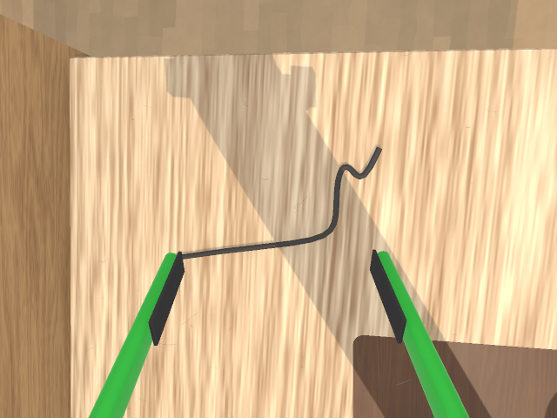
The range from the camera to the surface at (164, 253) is 35.3cm.
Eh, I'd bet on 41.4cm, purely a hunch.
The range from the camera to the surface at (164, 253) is 35.3cm.
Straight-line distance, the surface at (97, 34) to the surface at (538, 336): 144.1cm.
